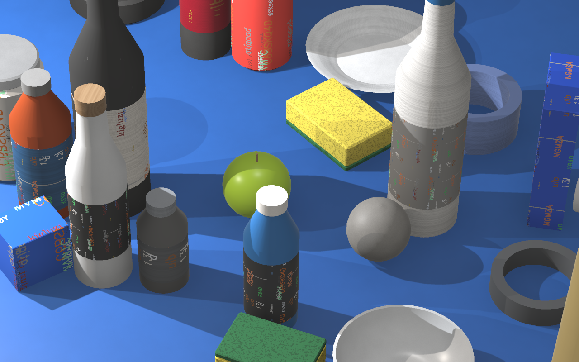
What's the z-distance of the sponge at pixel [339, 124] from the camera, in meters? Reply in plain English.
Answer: The camera sees the sponge at pixel [339, 124] at a depth of 1.93 m.
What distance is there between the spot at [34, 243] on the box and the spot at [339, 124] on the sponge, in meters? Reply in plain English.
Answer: The segment joining the spot at [34, 243] on the box and the spot at [339, 124] on the sponge has a length of 0.38 m.
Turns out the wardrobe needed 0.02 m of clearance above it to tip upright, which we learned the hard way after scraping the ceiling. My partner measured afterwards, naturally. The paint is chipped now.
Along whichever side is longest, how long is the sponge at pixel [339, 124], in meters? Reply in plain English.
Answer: Along its longest axis, the sponge at pixel [339, 124] measures 0.11 m.
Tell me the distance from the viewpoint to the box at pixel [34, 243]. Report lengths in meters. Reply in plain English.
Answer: Measured from the camera, the box at pixel [34, 243] is 1.75 m away.
